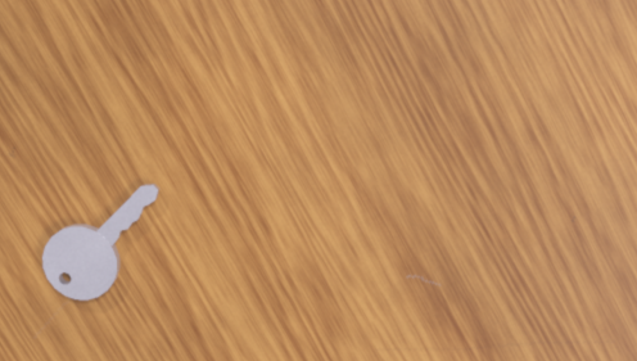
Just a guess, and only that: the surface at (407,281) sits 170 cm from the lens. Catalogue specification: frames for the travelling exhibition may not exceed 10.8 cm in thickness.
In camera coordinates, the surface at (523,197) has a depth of 23 cm.
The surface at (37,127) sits 23 cm from the camera.
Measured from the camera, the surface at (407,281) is 23.6 cm away.
